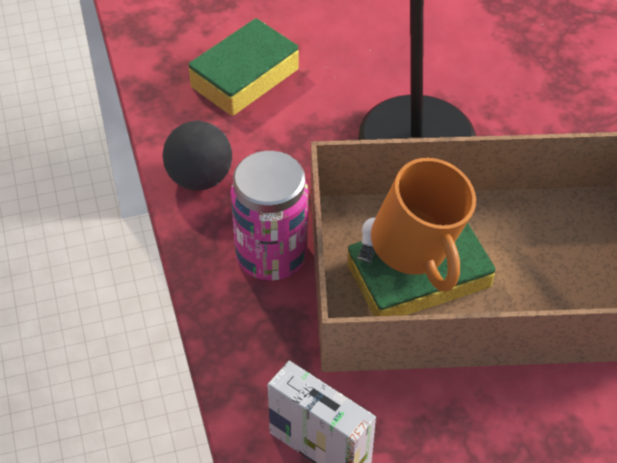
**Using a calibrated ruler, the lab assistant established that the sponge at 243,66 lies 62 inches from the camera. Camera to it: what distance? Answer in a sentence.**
Along the camera's viewing axis, the sponge at 243,66 is 62 inches out.

